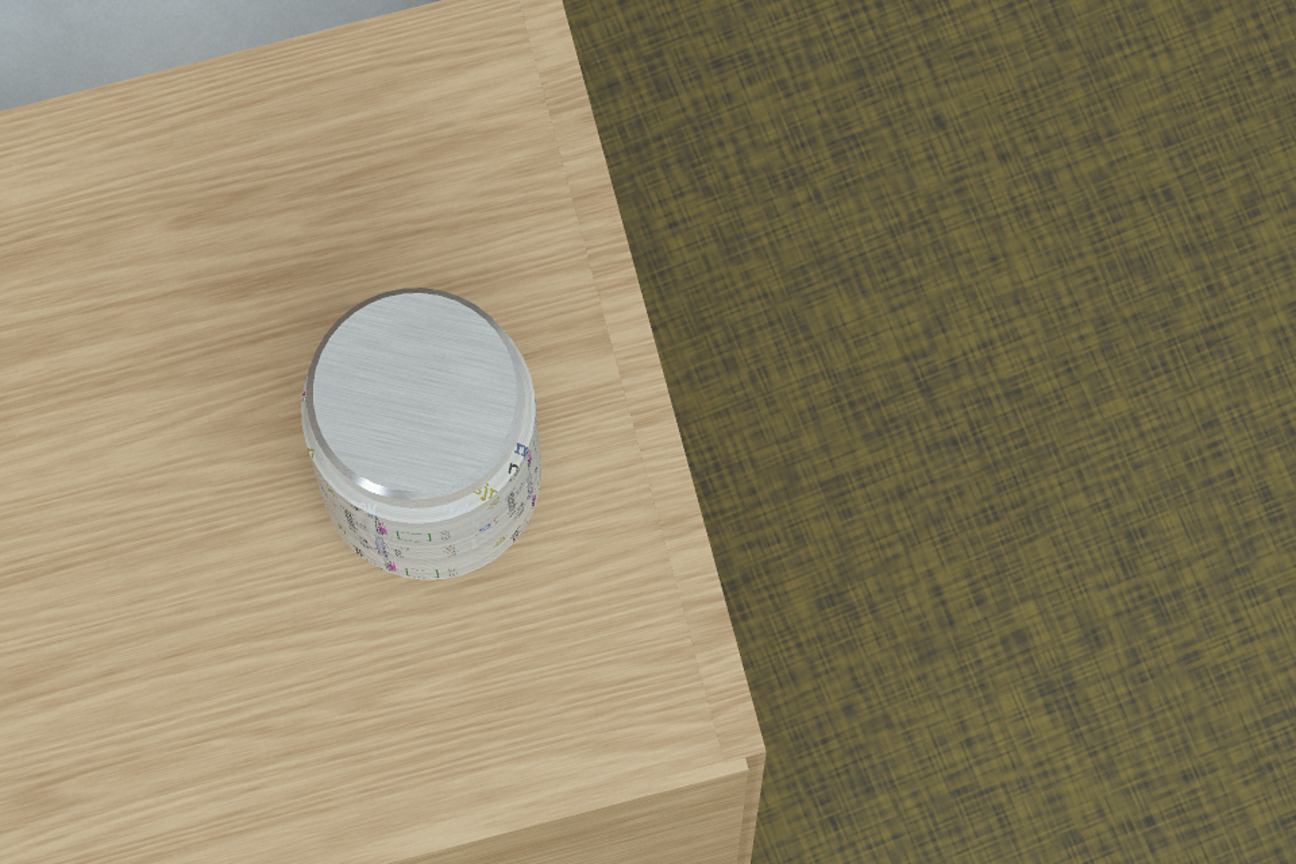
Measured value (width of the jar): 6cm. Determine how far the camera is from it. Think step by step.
Actual size = 6.0 cm (your figure)
Edge pixels: (311, 456), (534, 411)
Apparent size = √((534 − 311)² + (456 − 411)²) = 227 px
Focal length ≈ 4960 px
Depth = focal length × actual size ÷ apparent size = 4960 × 6.0 ÷ 227 = 131.1 cm
